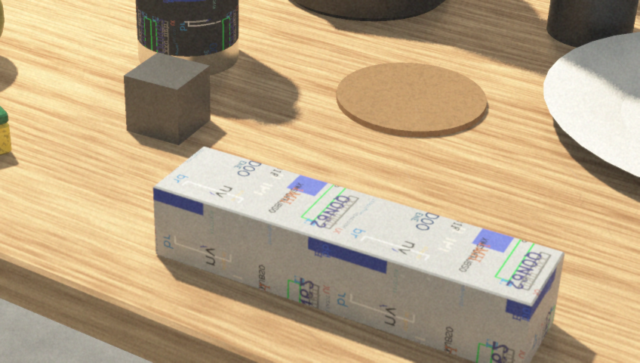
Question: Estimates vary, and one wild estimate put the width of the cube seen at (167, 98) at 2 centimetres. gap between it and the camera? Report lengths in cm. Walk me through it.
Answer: Actual span ≈ 5.1 cm
Edges: (124, 98), (210, 98)
Span in the image = 210 - 124 = 86 px
Focal length ≈ 1230 px
Distance = focal length * actual span / span in the image = 1230 * 5.1 / 86 = 72.9 cm
